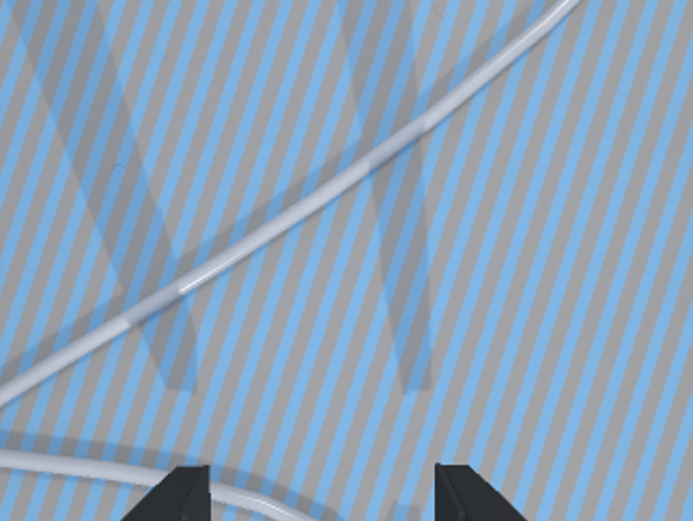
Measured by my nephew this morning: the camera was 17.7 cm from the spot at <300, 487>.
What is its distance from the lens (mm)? 177mm.
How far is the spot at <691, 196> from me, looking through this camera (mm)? ~181mm.
